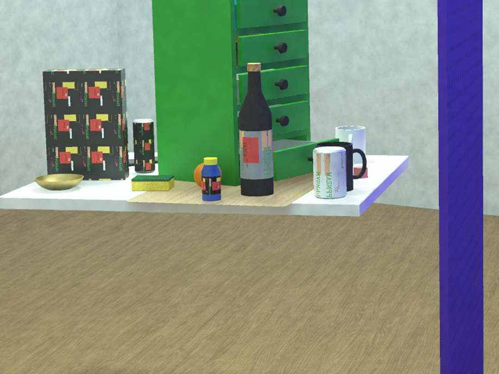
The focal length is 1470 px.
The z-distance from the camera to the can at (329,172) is 3.29 m.
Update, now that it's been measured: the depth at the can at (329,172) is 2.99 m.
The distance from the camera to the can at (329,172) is 2.99 m.
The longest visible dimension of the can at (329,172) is 0.11 m.
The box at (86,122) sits 3.29 m from the camera.
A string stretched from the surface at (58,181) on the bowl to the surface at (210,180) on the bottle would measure 0.37 m.
